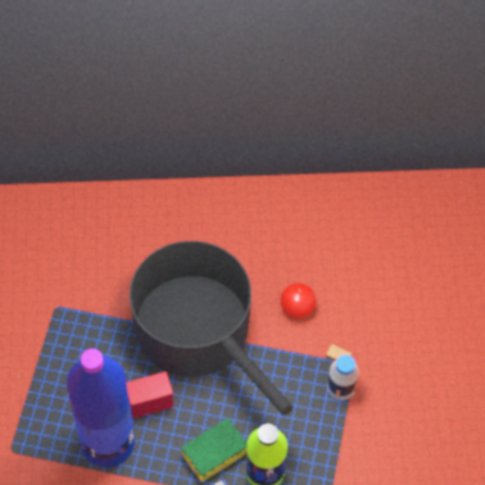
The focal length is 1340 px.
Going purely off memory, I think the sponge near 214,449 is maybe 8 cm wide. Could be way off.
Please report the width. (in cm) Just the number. 7
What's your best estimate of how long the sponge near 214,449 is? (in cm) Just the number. 9
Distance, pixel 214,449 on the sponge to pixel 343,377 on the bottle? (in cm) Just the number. 24
